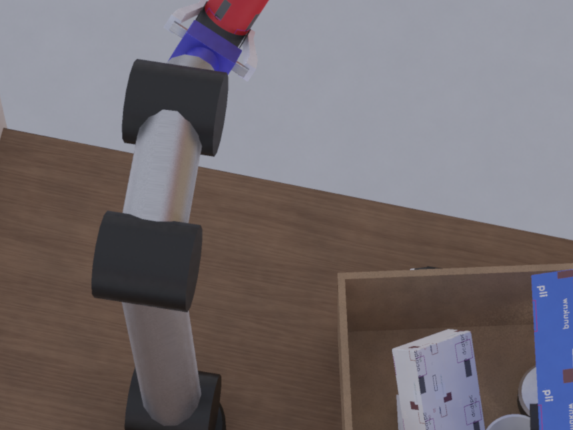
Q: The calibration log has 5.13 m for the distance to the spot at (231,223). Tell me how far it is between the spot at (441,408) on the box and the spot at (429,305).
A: approx. 0.28 m
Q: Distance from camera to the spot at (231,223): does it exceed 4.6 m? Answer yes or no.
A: yes
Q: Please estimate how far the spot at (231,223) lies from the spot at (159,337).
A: approx. 0.75 m
